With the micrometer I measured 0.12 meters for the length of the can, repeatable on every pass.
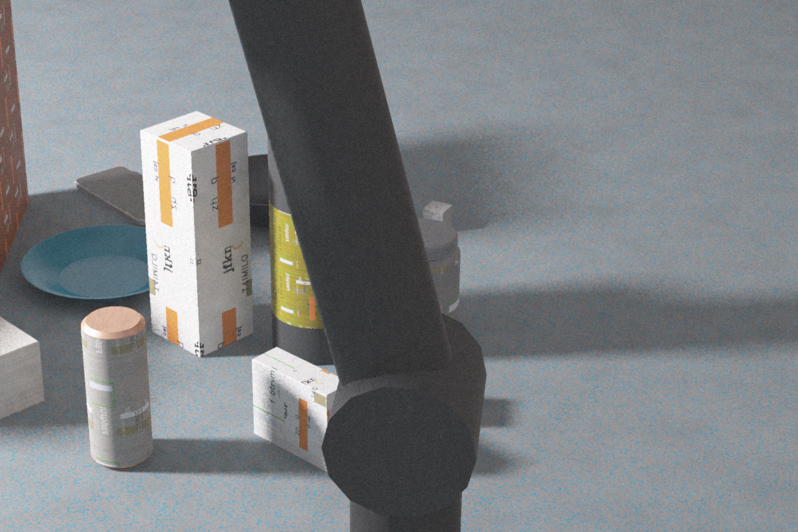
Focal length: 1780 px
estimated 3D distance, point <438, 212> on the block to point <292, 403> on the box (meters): 0.4
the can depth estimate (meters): 1.26
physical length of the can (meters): 0.12
